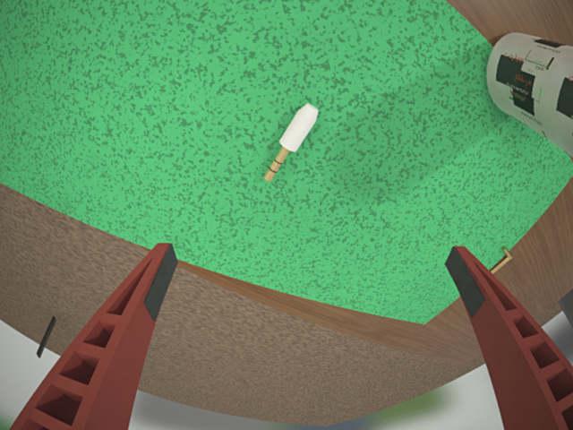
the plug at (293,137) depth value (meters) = 0.173
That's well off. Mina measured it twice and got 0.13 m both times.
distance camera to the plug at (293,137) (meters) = 0.13
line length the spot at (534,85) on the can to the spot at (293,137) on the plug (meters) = 0.117
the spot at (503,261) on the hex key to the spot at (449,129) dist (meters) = 0.159
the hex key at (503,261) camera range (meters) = 0.206
